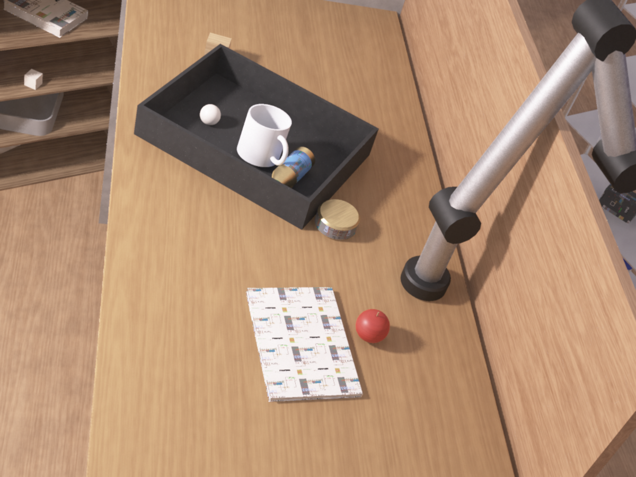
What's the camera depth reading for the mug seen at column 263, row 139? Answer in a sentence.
The range from the camera to the mug seen at column 263, row 139 is 1.92 m.

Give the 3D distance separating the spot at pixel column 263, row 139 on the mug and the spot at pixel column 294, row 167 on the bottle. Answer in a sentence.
The straight-line distance between the spot at pixel column 263, row 139 on the mug and the spot at pixel column 294, row 167 on the bottle is 0.08 m.

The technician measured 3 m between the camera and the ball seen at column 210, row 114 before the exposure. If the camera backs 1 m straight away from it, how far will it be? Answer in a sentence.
It works out to 4 m.

